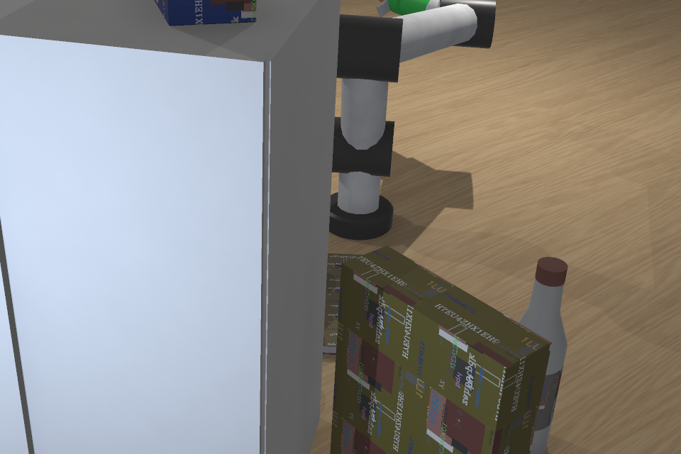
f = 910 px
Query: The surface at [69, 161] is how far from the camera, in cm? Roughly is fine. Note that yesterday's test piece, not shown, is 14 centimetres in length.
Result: Roughly 62 centimetres from the viewpoint.
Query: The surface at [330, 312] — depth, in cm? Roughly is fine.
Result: Roughly 120 centimetres from the viewpoint.
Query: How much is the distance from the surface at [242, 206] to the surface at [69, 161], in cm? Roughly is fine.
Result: I get 12 centimetres.
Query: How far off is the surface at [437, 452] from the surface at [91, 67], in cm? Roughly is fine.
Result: roughly 44 centimetres
